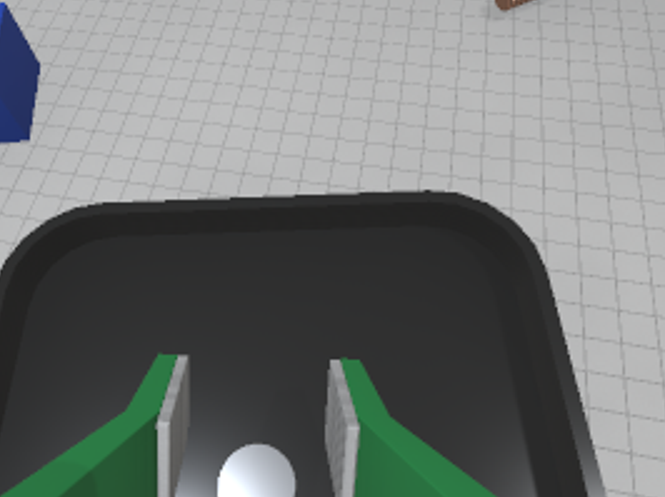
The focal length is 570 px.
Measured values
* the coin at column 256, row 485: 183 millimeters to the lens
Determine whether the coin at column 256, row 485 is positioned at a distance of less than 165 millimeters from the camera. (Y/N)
N

